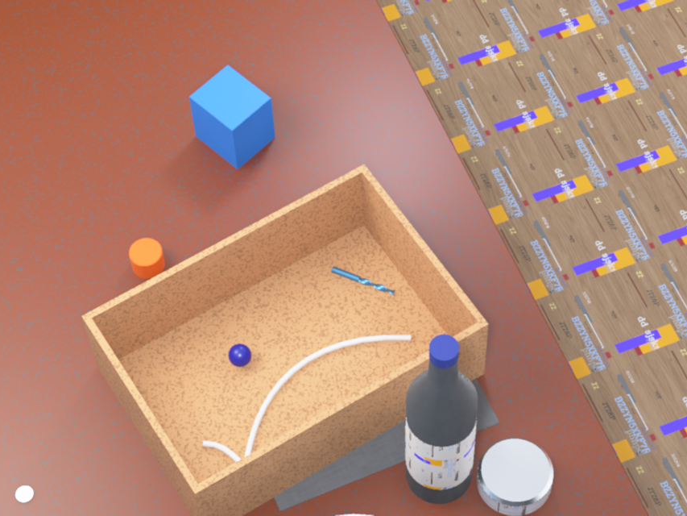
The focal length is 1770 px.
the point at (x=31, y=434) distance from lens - 2.07 m
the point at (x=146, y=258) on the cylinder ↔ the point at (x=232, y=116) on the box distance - 0.21 m
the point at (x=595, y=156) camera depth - 3.04 m
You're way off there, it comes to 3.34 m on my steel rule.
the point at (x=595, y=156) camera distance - 3.34 m
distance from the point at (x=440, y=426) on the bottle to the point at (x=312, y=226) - 0.42 m
